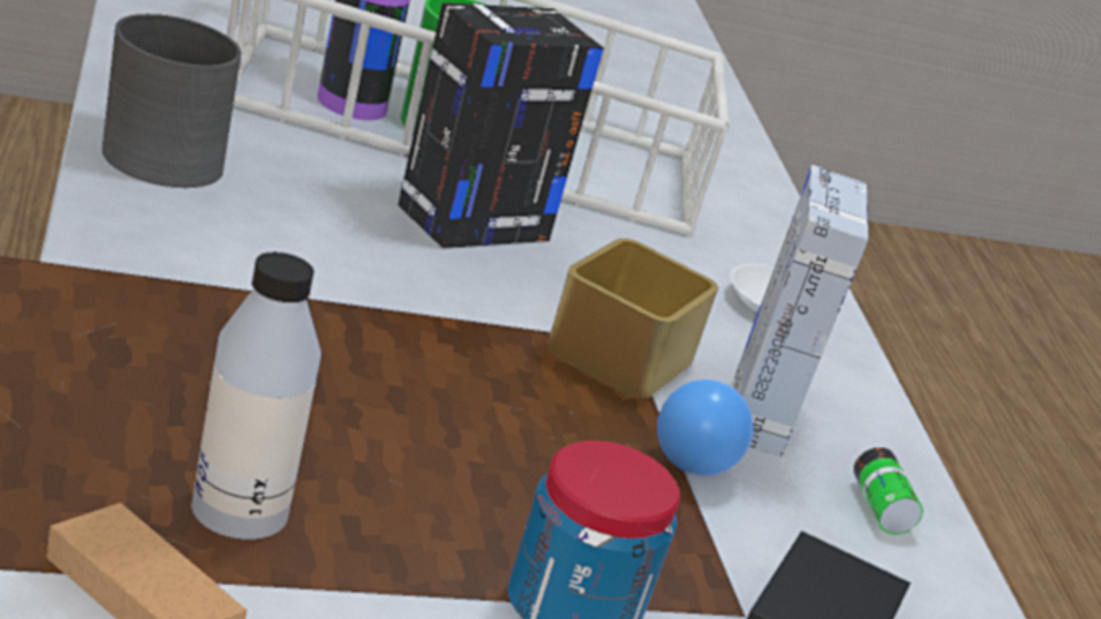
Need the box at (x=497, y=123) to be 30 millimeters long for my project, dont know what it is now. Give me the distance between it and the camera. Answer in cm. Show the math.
Actual span ≈ 18.4 cm
Opposite edges: (474, 245), (526, 6)
Span in the image = √((526 − 474)² + (245 − 6)²) = 245 px
Focal length ≈ 1630 px
Distance from the camera = focal length × actual span / span in the image = 1630 × 18.4 / 245 = 122.4 cm
